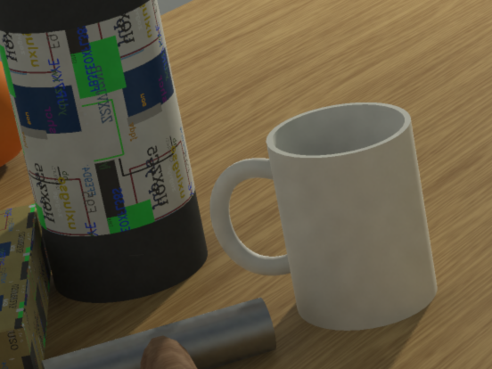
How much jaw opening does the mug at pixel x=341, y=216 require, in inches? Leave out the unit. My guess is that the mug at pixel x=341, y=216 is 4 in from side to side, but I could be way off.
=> 4.3
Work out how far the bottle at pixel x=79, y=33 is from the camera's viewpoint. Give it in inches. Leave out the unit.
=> 34.2
